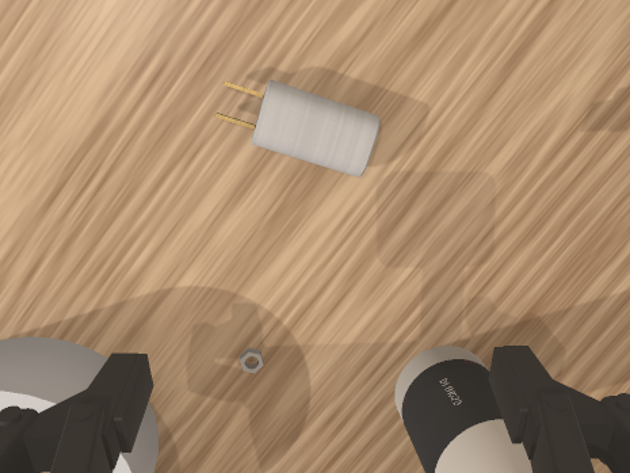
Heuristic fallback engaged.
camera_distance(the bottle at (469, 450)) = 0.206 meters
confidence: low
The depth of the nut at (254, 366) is 0.273 meters.
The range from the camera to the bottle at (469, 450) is 0.209 meters.
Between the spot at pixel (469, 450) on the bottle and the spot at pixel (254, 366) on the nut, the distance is 0.107 meters.
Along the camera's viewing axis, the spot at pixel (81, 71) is 0.239 meters out.
